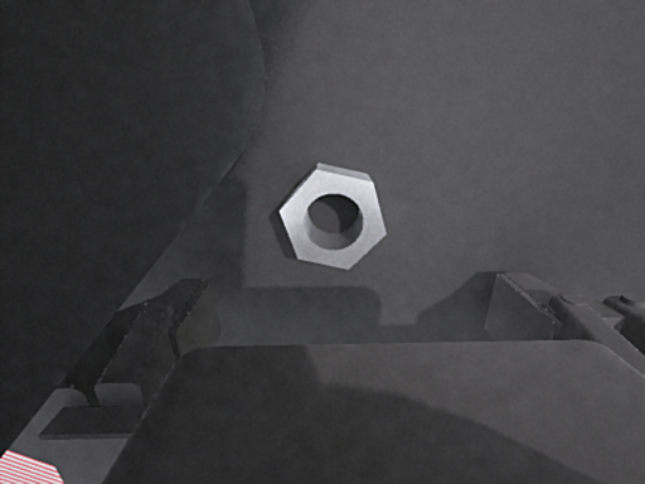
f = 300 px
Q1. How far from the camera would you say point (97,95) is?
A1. Its depth is about 0.01 m.

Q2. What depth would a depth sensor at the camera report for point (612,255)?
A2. The depth is 0.095 m.

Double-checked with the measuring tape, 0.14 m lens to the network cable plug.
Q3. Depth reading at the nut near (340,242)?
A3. Roughly 0.088 m from the viewpoint.

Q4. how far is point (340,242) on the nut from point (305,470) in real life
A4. The distance is about 0.065 m.

